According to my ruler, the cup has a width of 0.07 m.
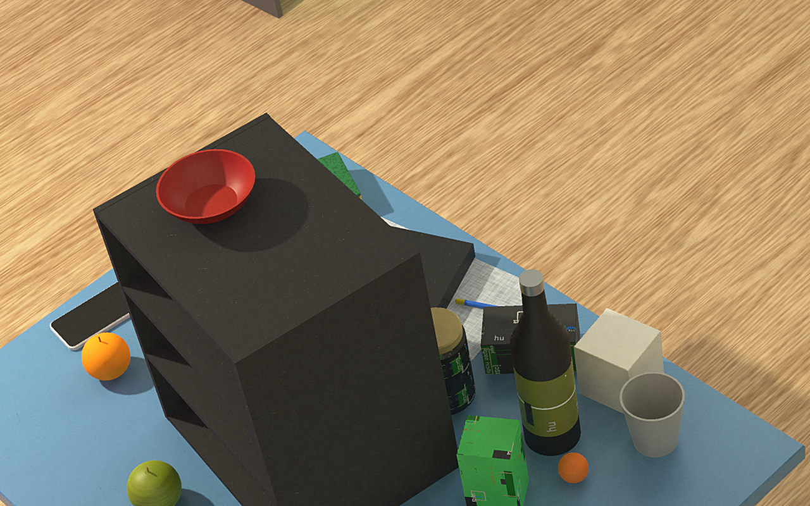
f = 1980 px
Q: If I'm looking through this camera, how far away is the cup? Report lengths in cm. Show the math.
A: Real span ≈ 7.0 cm (given)
Endpoints: (624, 414), (681, 414)
Span in pixels = 681 - 624 = 57 px
Depth = focal length * real span / span in pixels = 1980 * 7.0 / 57 = 243.2 cm
